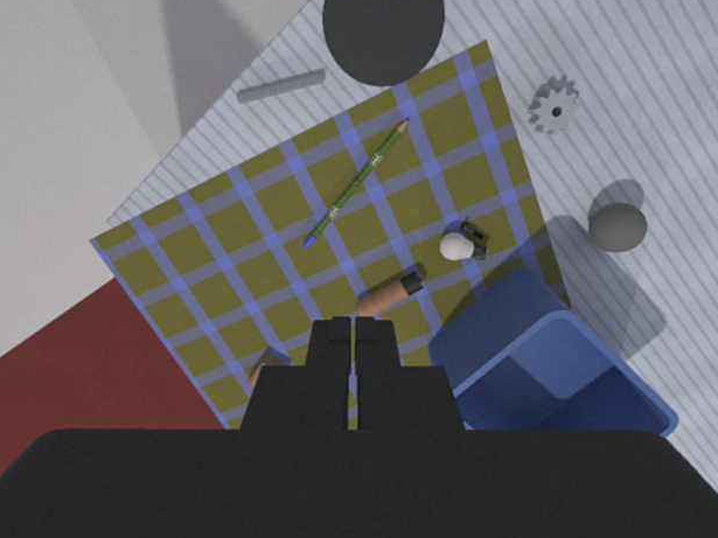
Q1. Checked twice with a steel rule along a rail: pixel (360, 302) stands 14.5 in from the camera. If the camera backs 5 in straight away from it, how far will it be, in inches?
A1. 19.5 in

